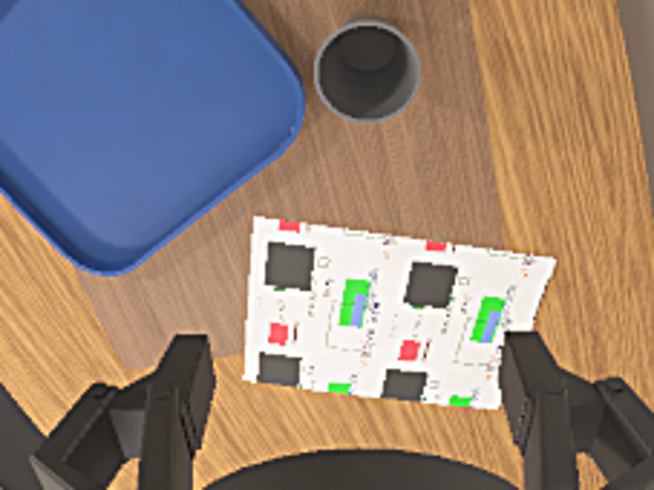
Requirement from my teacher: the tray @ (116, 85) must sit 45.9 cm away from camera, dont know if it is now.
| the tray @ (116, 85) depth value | 52.8 cm. |
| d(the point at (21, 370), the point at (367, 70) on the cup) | 55.9 cm. |
